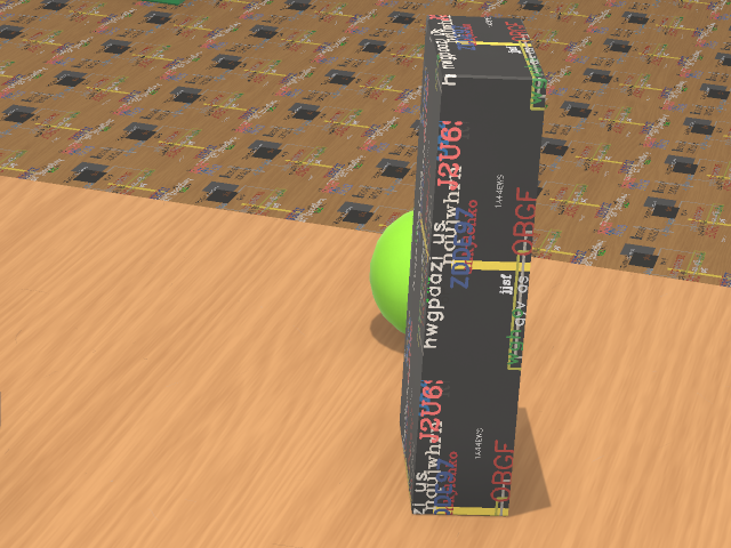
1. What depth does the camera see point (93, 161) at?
302.4 cm
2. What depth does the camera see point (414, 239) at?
87 cm
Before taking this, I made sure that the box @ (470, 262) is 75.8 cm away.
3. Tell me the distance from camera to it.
75.8 cm
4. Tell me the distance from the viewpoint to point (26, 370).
89.2 cm
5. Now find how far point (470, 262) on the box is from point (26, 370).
22.6 cm
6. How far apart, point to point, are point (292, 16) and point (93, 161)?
79.3 cm
